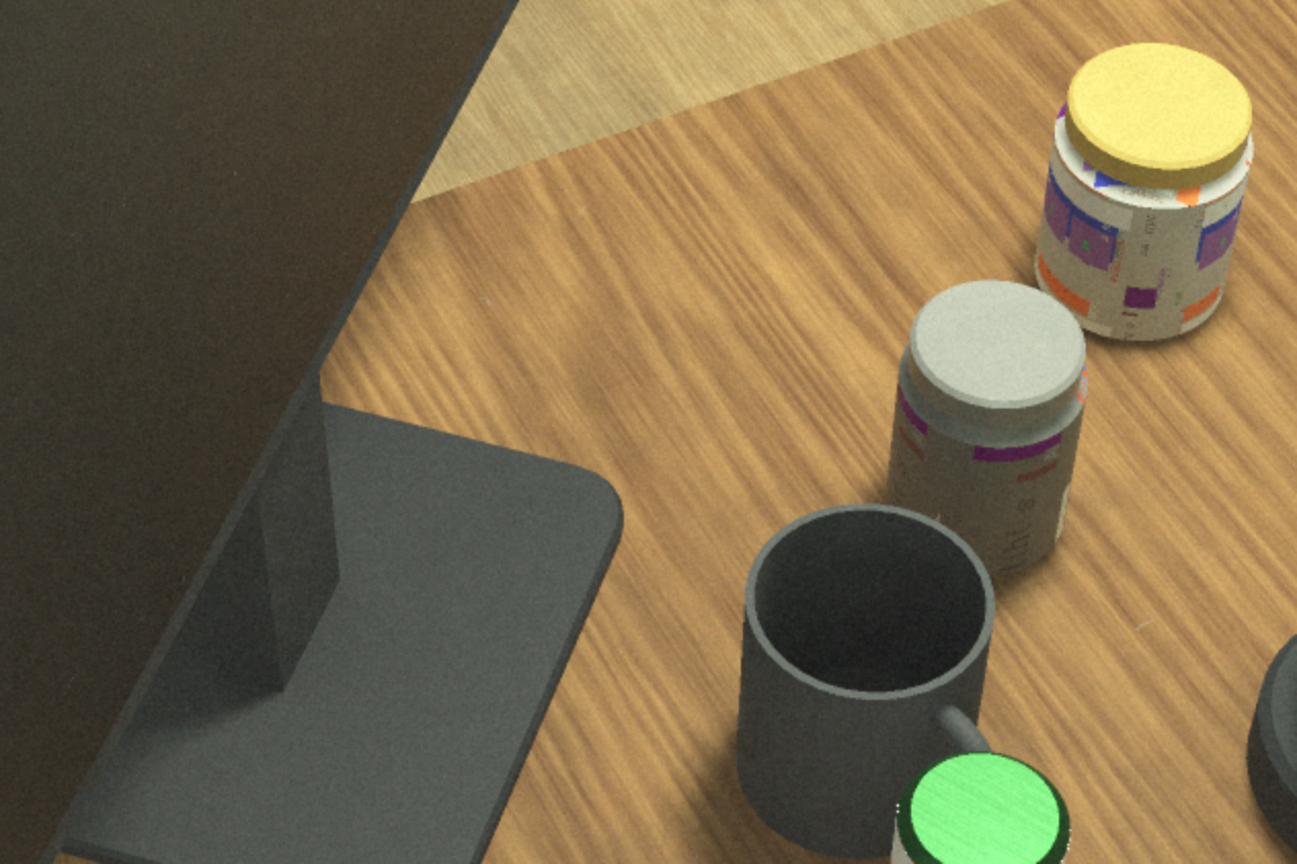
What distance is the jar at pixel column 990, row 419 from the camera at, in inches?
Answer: approximately 44 in
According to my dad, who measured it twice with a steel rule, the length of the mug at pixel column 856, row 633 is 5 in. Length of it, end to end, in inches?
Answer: 5 in
